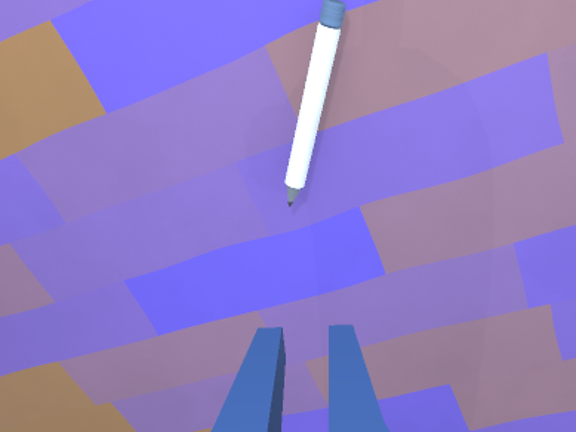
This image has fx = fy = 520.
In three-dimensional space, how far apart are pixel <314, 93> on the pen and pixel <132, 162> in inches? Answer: 3.9
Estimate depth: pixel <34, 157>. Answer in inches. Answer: 10.8
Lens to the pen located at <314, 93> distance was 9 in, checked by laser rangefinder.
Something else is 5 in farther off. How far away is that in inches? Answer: 14
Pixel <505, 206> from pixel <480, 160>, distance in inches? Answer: 1.1
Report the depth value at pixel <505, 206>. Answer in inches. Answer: 9.8
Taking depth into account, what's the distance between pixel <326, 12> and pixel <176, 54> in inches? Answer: 2.8
